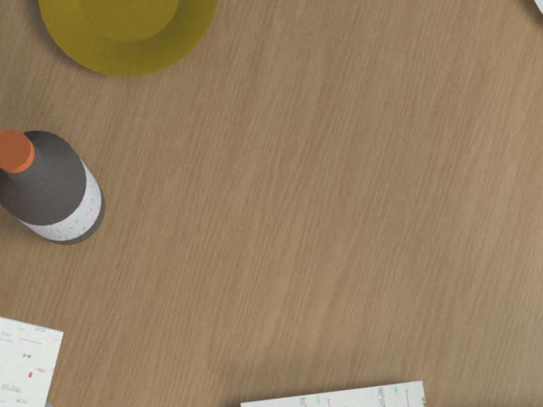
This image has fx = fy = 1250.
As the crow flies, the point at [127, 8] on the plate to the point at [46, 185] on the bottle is 0.31 m.
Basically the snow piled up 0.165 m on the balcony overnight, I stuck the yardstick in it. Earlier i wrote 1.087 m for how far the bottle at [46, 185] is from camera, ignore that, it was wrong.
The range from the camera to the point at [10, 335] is 0.936 m.
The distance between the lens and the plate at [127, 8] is 1.244 m.
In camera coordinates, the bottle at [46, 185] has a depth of 0.994 m.
